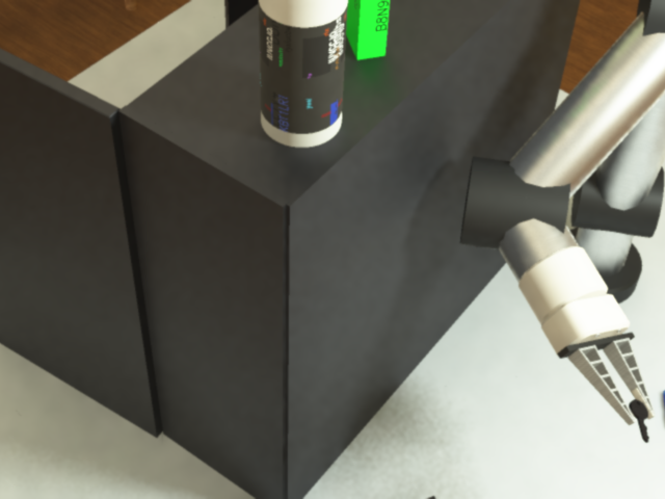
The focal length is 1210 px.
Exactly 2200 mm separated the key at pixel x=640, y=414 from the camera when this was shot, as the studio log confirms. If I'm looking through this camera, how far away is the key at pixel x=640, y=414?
2200 mm

